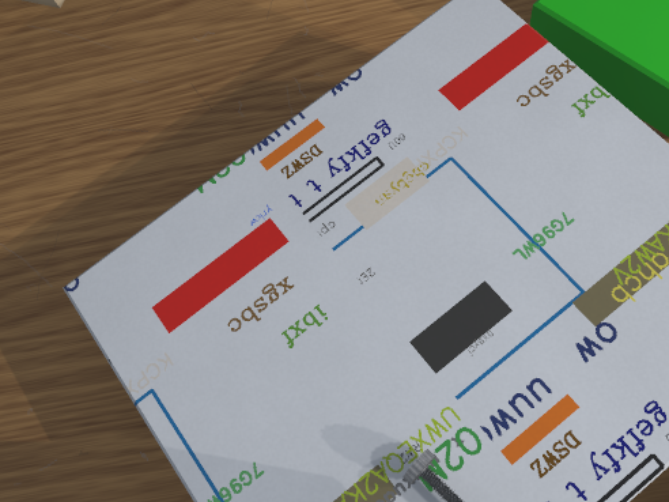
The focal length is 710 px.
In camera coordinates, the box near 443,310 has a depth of 15.3 cm.
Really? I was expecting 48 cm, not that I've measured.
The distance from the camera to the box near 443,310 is 15.3 cm.
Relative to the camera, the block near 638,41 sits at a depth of 19.9 cm.
